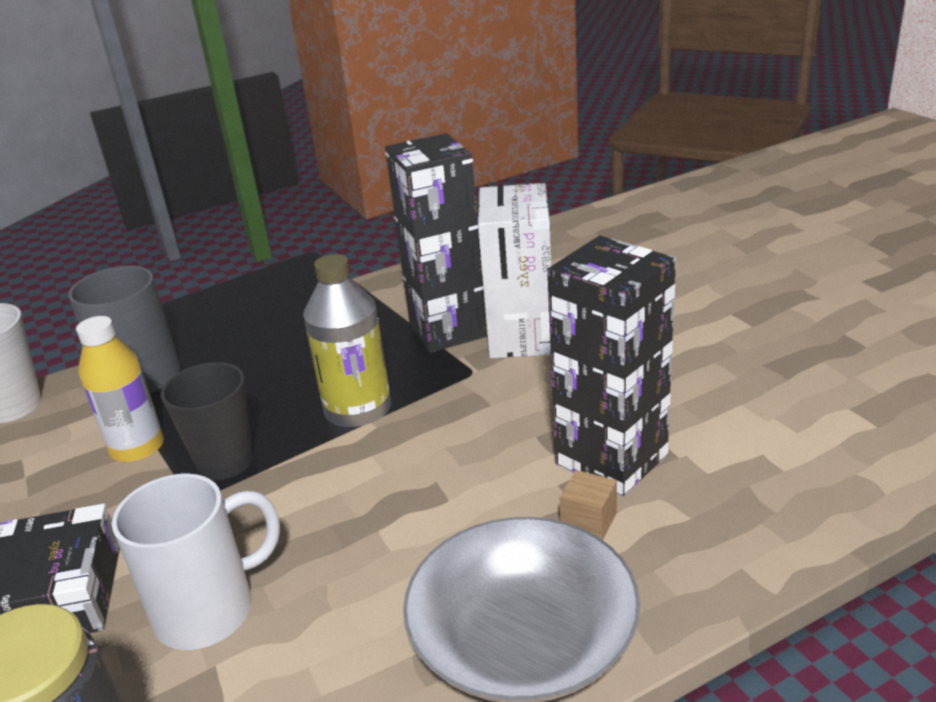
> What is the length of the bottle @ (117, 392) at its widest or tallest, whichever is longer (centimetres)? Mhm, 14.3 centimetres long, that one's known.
14.3 cm
